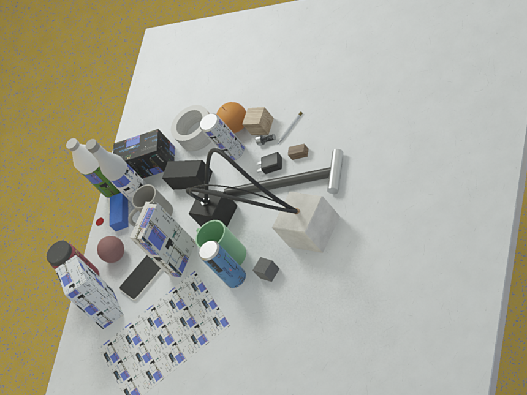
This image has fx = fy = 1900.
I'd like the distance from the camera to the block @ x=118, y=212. About 15.4 ft from the camera.
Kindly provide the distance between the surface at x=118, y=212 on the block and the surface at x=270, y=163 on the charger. Estimated: 1.4 ft.
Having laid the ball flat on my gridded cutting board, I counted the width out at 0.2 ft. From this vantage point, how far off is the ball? The camera is 14.2 ft from the ball.
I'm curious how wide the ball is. Based on your figure, 0.2 ft.
